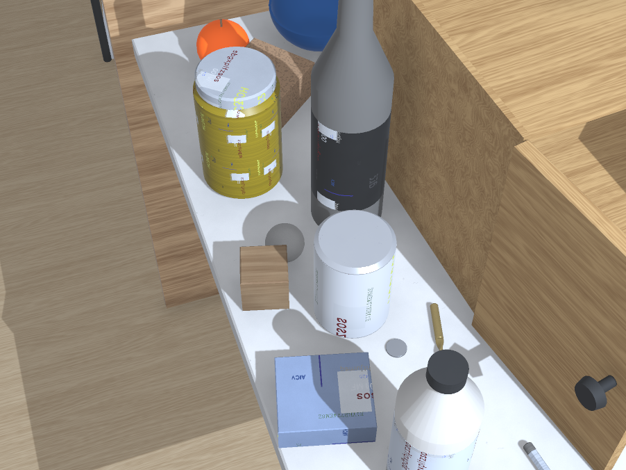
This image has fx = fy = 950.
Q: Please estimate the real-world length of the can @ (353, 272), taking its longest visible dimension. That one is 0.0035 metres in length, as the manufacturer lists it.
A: About 0.12 metres, going by the photo. Is 0.0035 metres a typo?
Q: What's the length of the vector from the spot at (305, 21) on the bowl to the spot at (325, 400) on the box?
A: That's roughly 0.55 metres.
